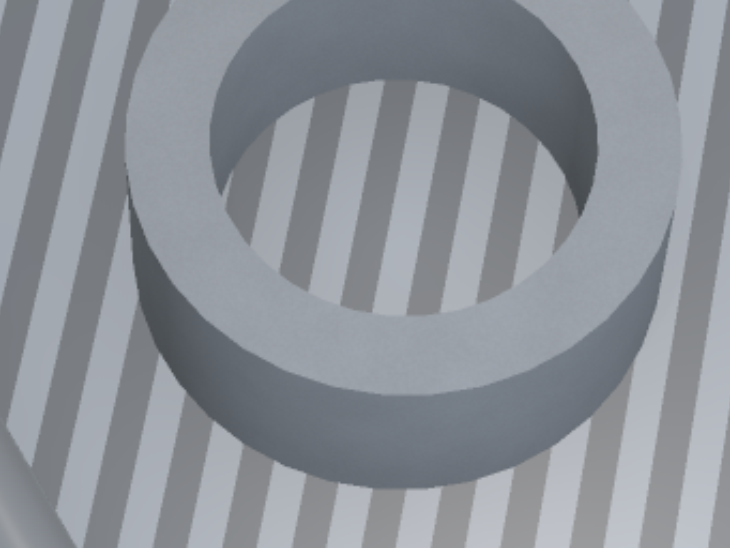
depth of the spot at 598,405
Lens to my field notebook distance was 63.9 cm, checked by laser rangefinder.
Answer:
86.9 cm
